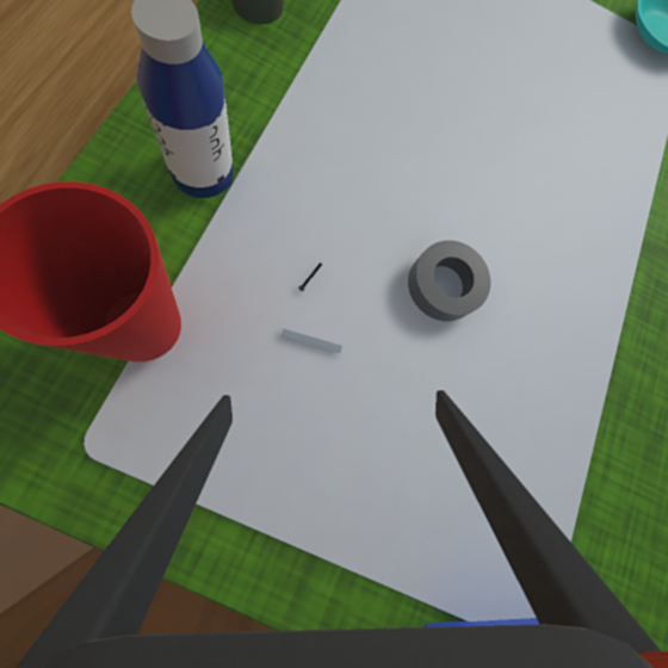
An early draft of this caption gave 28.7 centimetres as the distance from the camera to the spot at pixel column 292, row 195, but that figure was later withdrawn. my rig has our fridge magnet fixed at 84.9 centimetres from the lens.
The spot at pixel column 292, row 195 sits 32 centimetres from the camera.
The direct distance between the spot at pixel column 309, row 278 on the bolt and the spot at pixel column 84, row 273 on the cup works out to 14.2 centimetres.
